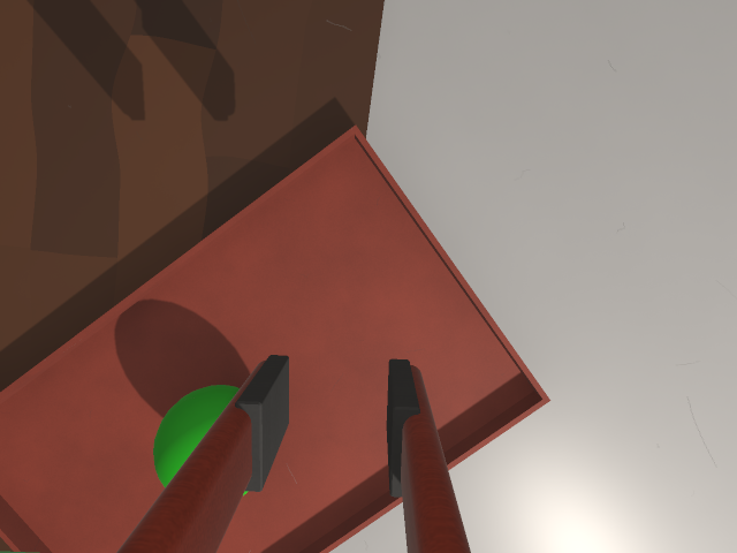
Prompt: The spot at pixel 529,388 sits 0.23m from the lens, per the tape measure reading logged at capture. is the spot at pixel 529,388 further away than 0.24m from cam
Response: No.

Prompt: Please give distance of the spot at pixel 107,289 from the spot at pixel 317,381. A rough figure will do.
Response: 0.12m.

